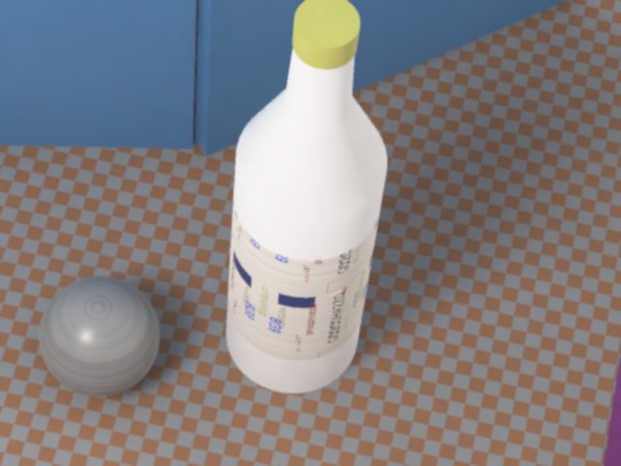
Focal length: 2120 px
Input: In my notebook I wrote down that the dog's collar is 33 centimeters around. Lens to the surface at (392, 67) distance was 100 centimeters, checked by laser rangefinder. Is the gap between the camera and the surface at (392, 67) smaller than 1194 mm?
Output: yep
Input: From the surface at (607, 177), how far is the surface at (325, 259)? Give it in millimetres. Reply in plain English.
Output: The vector from the surface at (607, 177) to the surface at (325, 259) has a length of 215 mm.
